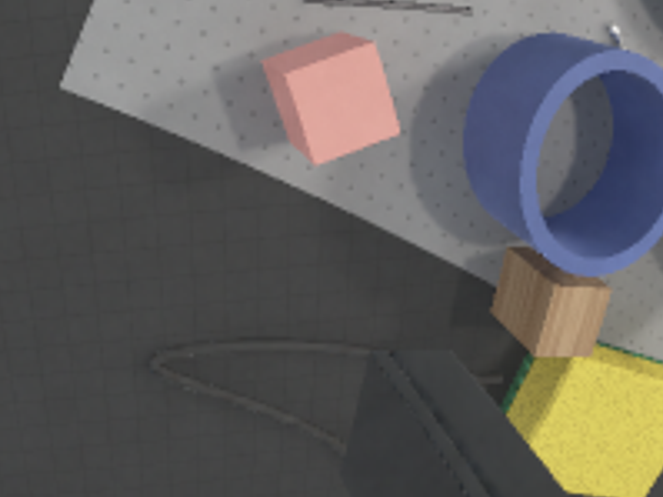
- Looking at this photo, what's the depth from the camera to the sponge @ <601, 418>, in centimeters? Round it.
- Close to 37 centimetres.
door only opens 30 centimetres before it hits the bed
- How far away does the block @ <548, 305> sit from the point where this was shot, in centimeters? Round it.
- It's about 32 centimetres away.
